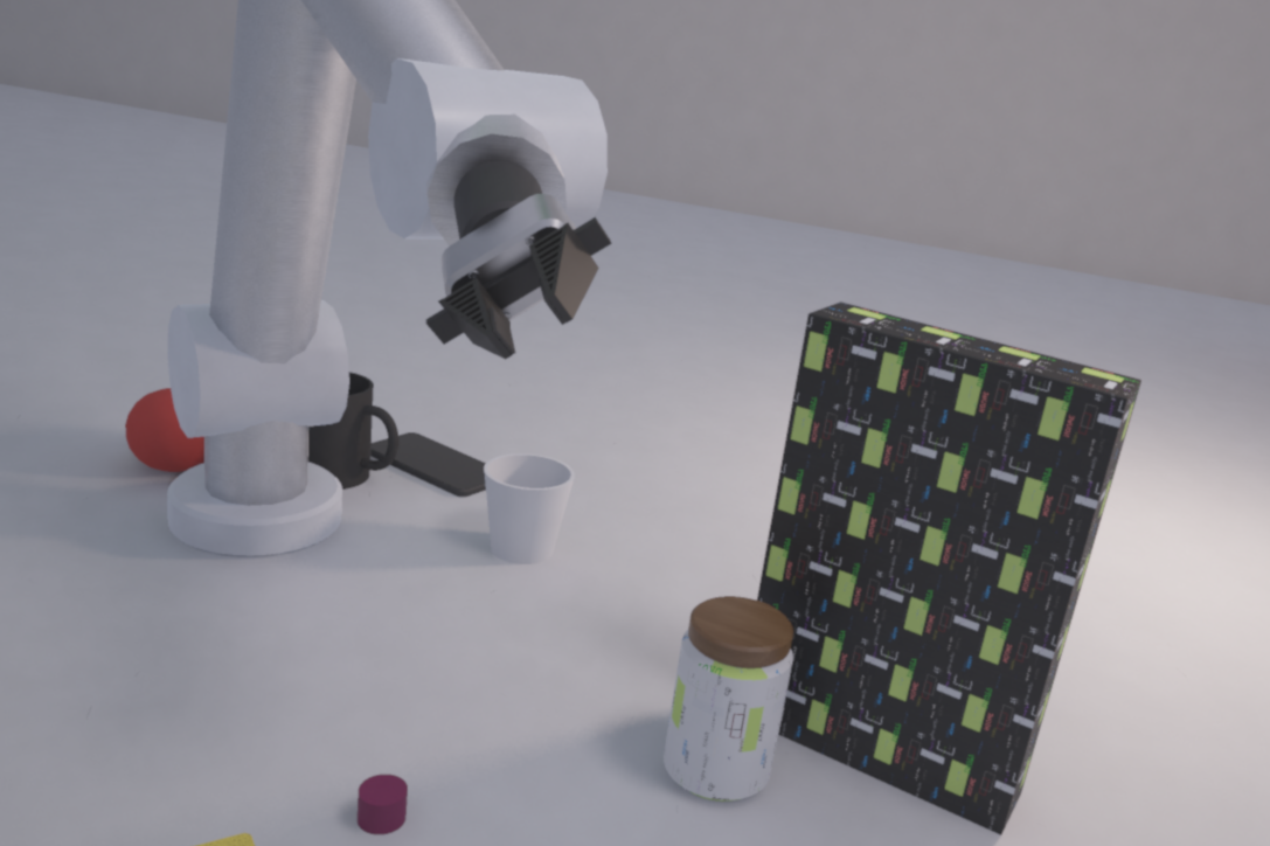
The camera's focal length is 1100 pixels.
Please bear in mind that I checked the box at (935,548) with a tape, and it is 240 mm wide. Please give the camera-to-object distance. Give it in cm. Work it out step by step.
Actual size ≈ 24.0 cm, as given
Edge pixels: (771, 519), (1075, 608)
Size in the image = sqrt((1075 - 771)^2 + (608 - 519)^2) = 317 px
Depth = focal length * actual size / size in the image = 1100 * 24.0 / 317 = 83.3 cm
